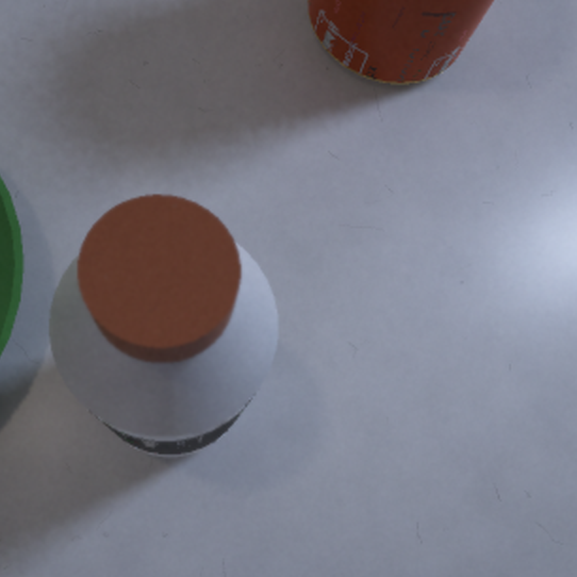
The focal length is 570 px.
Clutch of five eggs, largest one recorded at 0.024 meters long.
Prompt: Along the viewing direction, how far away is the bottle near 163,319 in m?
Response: Around 0.102 m.

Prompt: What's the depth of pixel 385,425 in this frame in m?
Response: Around 0.219 m.

